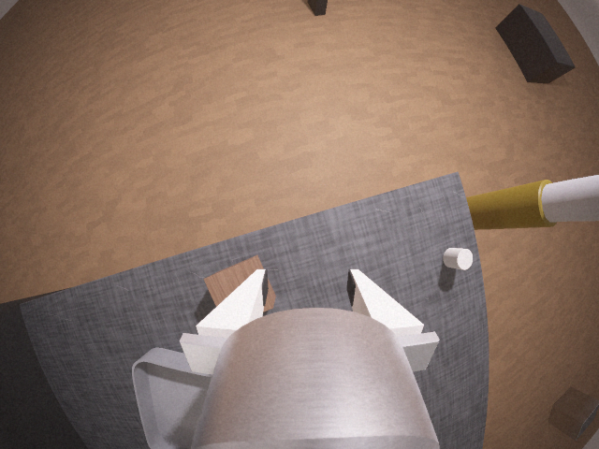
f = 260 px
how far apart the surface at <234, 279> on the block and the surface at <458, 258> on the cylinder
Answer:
274 millimetres
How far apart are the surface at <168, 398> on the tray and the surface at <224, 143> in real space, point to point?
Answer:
883 millimetres
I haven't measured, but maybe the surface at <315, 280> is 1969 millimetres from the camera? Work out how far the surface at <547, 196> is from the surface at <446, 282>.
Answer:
259 millimetres
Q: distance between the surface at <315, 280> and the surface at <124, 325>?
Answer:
295 millimetres
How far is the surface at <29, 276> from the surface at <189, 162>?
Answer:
1265 millimetres
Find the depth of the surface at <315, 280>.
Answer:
315 millimetres
